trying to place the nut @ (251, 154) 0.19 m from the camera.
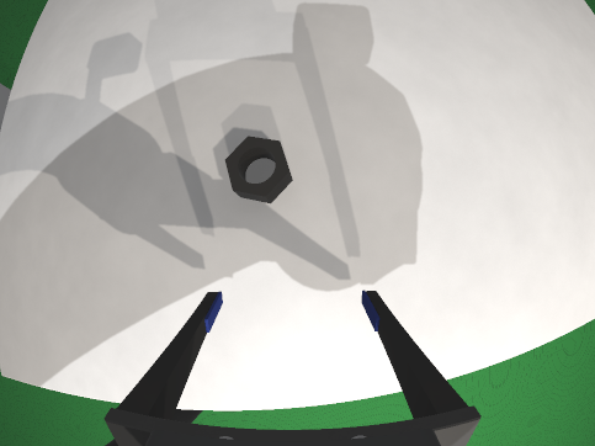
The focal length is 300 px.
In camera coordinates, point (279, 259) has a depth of 0.199 m.
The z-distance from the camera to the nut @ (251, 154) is 0.2 m.
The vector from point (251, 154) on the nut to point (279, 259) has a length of 0.073 m.
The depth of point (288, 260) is 0.198 m.
